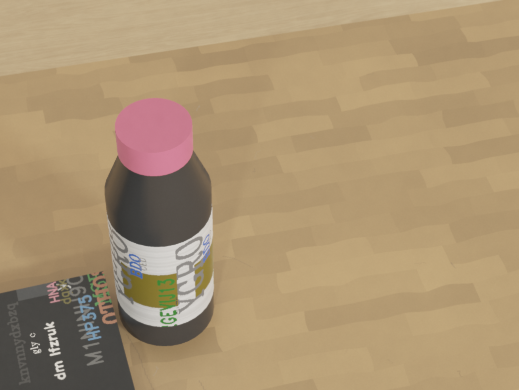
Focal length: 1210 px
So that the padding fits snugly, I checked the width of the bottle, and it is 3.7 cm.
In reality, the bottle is 3.7 cm wide.
